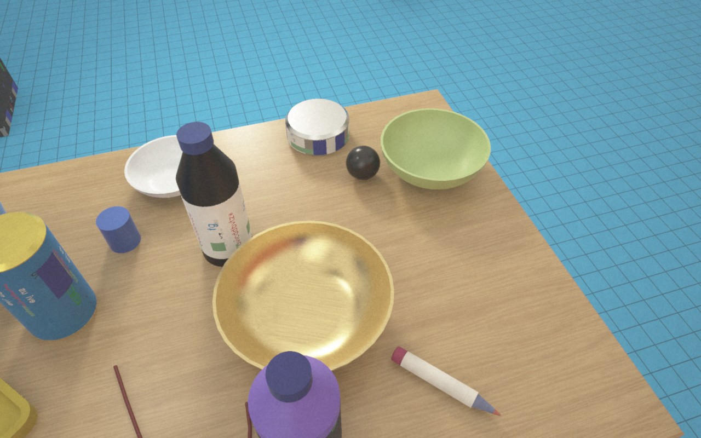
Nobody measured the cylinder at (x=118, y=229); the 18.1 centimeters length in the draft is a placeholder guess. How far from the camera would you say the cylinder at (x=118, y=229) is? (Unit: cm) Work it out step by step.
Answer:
Physical size ~ 5.2 cm
Endpoints: (107, 208), (129, 251)
Size in the image = sqrt((129 - 107)**2 + (251 - 208)**2) = 48 px
Focal length ~ 510 px
Depth = focal length * physical size / size in the image = 510 * 5.2 / 48 = 55.2 cm
